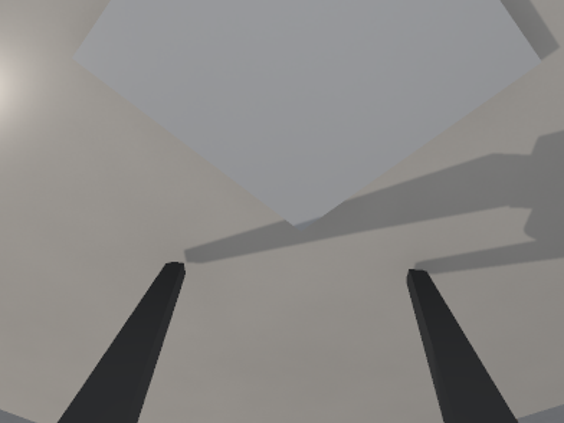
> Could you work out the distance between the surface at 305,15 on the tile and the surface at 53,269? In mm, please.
119 mm.
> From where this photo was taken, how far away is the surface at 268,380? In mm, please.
176 mm.
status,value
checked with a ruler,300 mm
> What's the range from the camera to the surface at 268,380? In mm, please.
300 mm.
